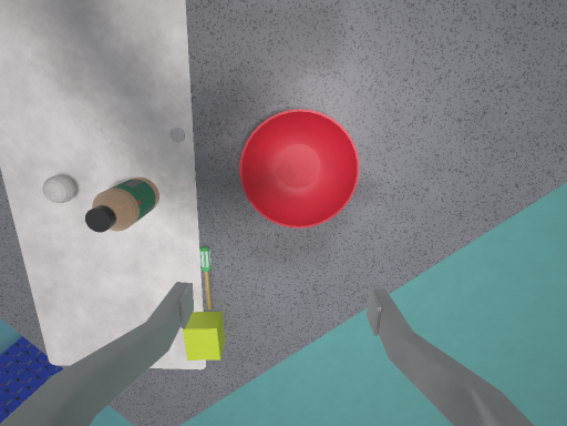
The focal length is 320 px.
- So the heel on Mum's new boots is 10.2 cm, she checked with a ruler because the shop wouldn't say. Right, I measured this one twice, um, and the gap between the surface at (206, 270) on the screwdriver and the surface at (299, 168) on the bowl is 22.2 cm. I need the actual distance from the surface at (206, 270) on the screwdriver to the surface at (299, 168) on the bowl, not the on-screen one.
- 22.2 cm
